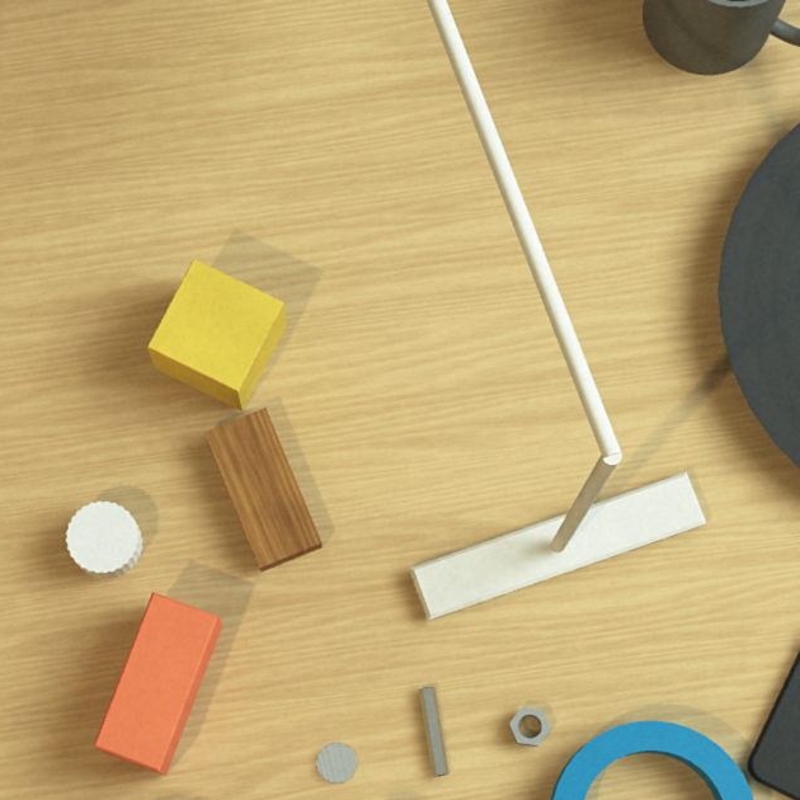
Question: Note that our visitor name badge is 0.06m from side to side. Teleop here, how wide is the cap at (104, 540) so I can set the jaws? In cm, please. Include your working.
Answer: Depth ≈ 130.0 cm
Opposite edges: (71, 556), (136, 524)
Size in the image = sqrt((136 - 71)^2 + (556 - 524)^2) = 72 px
Focal length ≈ 2390 px
Actual size = depth * size in the image / focal length = 130.0 * 72 / 2390 = 3.9 cm
